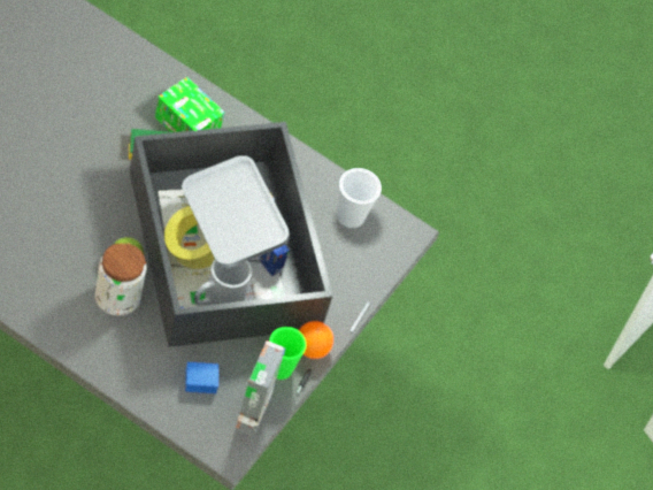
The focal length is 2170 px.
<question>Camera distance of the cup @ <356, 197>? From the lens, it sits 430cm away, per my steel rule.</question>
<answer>430cm.</answer>
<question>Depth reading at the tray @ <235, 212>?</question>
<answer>413cm.</answer>
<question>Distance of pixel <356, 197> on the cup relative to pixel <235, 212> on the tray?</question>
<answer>29cm.</answer>
